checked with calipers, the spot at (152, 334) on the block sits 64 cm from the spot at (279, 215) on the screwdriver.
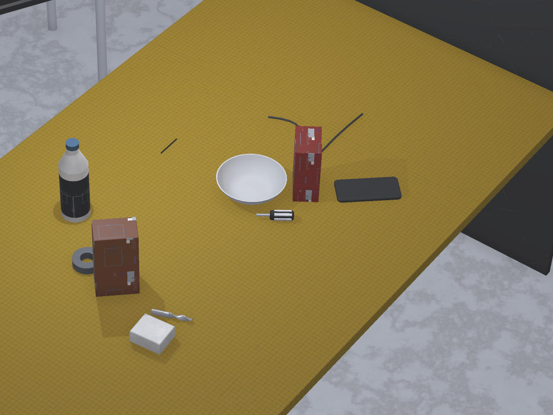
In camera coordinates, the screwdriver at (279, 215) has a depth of 566 cm.
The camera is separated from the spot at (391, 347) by 642 cm.
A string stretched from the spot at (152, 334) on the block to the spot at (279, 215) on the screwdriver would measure 64 cm.
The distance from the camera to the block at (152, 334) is 526 cm.
